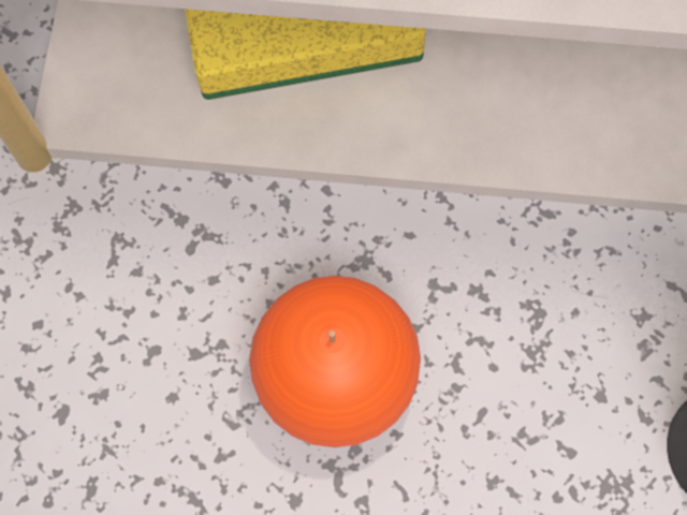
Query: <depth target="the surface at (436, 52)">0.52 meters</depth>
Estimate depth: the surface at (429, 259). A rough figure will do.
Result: Depth: 0.5 meters.
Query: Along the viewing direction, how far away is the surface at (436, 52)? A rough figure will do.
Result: Based on your figure, 0.52 meters.
